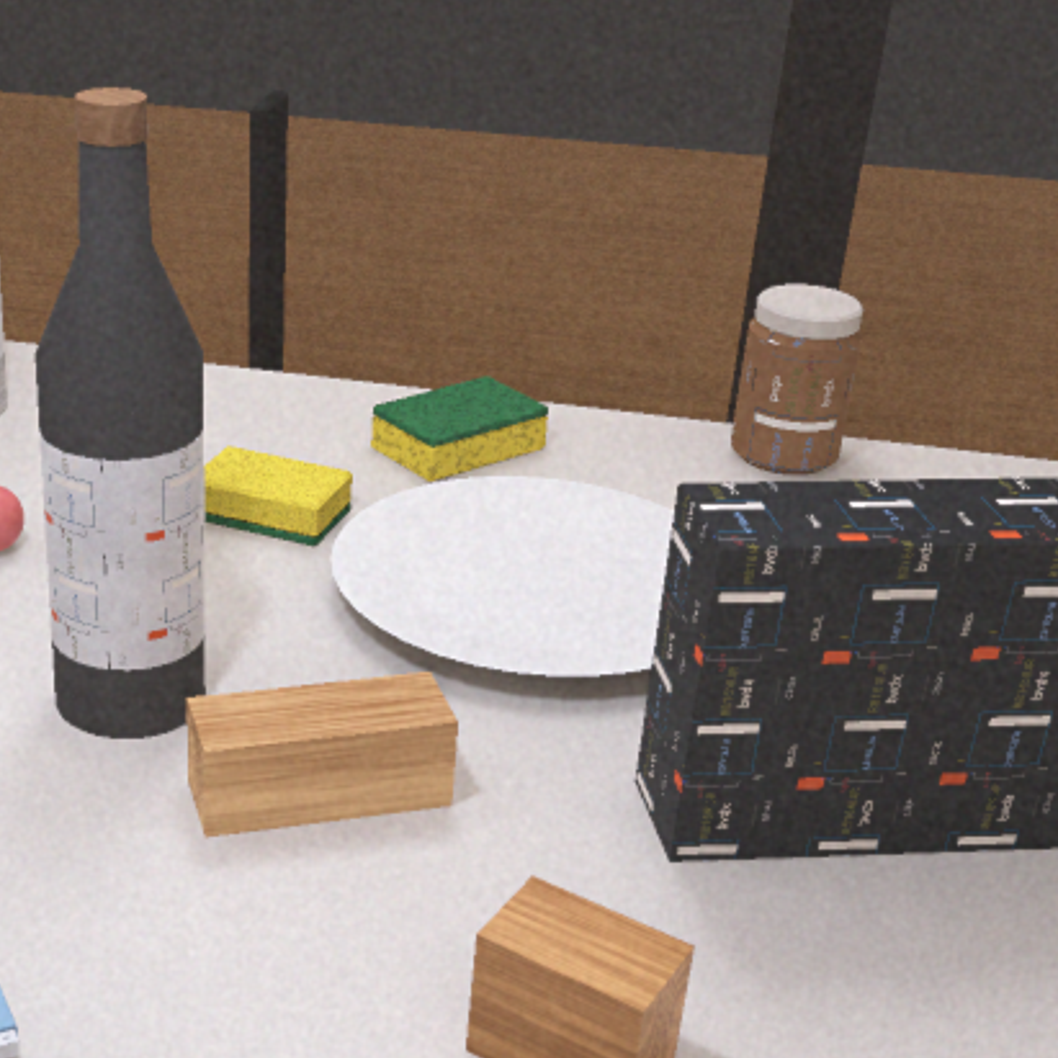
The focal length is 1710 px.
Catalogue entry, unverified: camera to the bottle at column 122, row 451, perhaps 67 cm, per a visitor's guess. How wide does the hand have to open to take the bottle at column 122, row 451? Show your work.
Depth: about 76.9 cm
Edges: (40, 414), (202, 412)
Apparent size = sqrt((202 - 40)^2 + (414 - 412)^2) = 162 px
Actual size = depth * apparent size / focal length = 76.9 * 162 / 1710 = 7.3 cm
